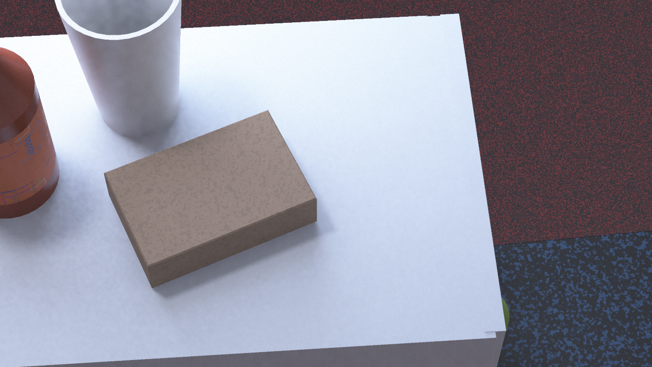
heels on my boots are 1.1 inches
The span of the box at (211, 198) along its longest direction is 4 inches.
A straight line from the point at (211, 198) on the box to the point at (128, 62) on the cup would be 3.4 inches long.
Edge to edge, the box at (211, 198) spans 2.8 inches.
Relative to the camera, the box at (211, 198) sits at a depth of 31.3 inches.
